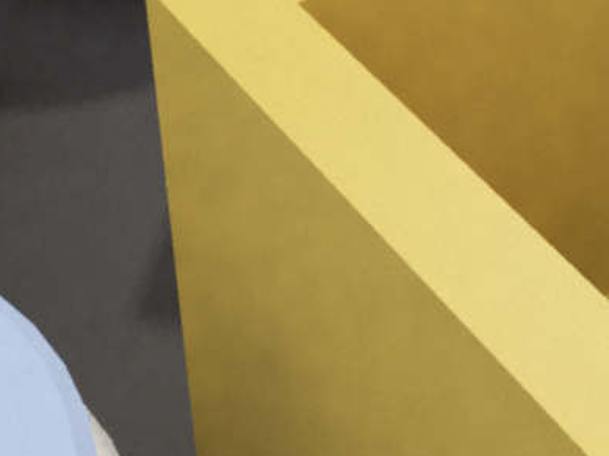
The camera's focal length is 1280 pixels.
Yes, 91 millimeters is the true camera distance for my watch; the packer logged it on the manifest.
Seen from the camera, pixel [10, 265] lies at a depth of 281 millimeters.
